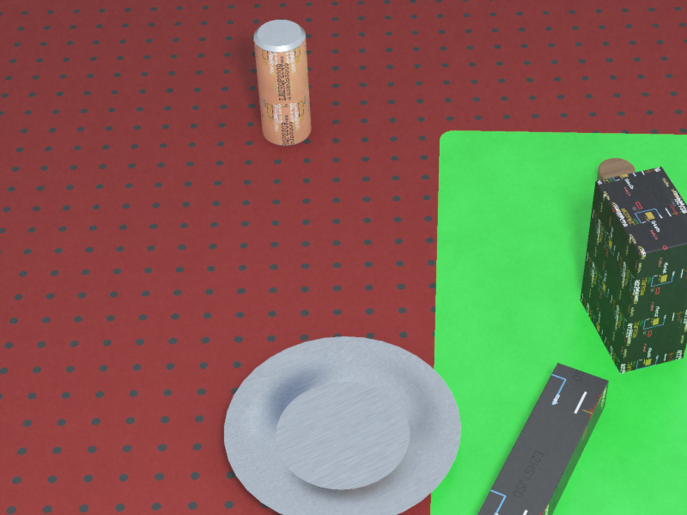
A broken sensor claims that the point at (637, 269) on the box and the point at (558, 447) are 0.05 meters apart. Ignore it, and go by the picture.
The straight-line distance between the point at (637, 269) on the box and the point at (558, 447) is 0.16 meters.
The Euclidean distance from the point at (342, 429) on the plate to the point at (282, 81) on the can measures 0.4 meters.
